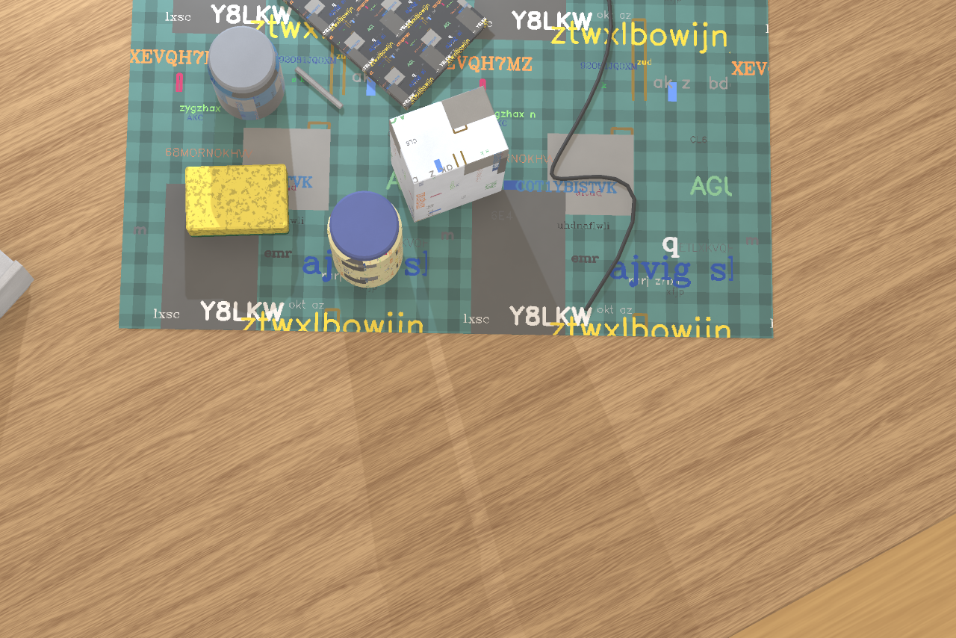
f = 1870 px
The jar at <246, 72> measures 0.07 m across.
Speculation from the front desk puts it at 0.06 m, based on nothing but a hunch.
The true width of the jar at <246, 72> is 0.07 m.
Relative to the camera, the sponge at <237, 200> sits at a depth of 1.83 m.
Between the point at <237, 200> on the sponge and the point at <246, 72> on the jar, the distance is 0.13 m.
